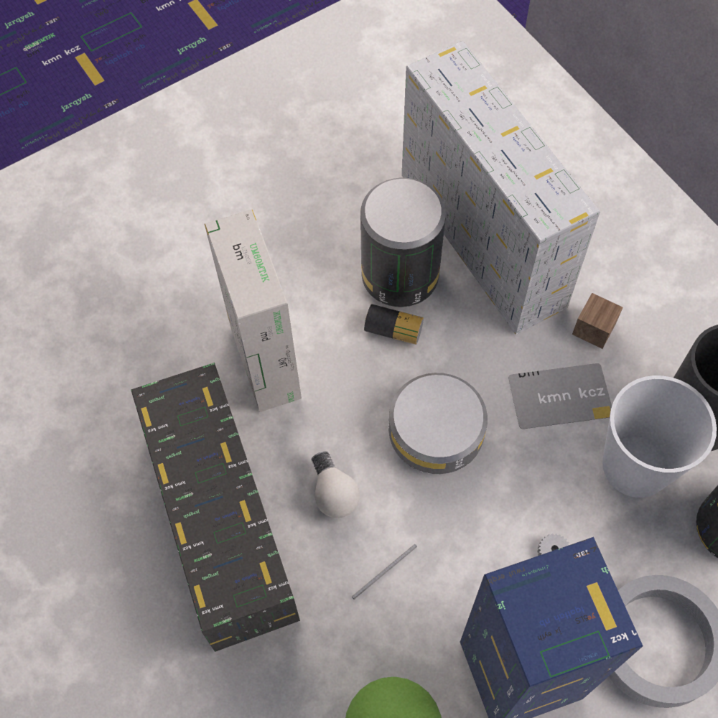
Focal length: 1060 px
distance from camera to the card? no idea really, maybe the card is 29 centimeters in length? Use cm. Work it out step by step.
Actual span ≈ 8.5 cm
Endpoints: (514, 402), (607, 389)
Apparent span = √((607 - 514)² + (402 - 389)²) = 94 px
Depth = focal length × actual span / apparent span = 1060 × 8.5 / 94 = 95.9 cm
